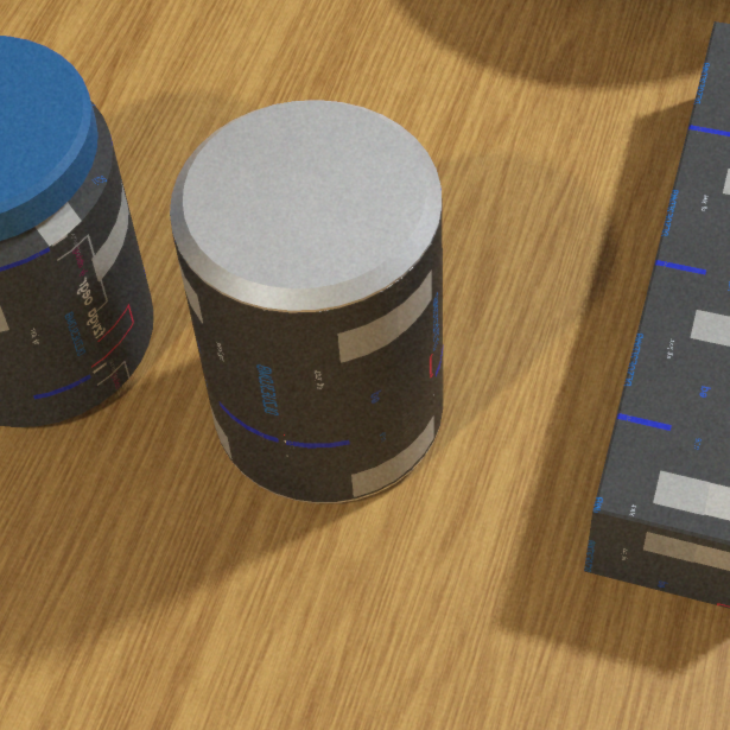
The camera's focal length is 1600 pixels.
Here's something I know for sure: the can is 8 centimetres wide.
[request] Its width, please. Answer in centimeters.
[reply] 8 centimetres, going by the figure you gave.
